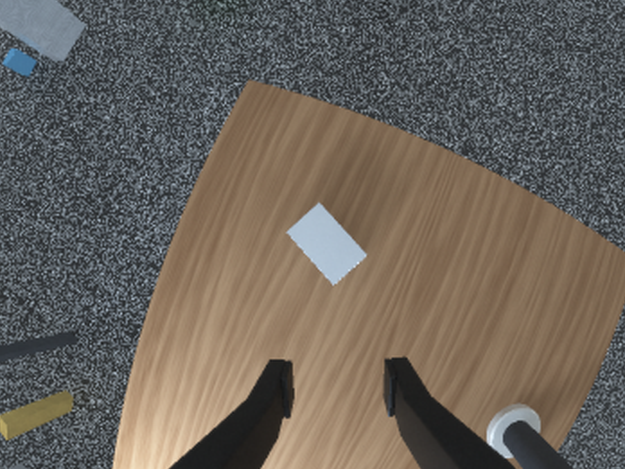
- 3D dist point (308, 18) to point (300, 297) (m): 1.495
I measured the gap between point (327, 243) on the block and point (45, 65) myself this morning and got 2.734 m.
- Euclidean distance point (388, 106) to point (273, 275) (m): 1.093
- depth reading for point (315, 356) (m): 0.455
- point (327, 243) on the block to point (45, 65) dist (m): 2.734
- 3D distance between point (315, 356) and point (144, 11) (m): 2.227
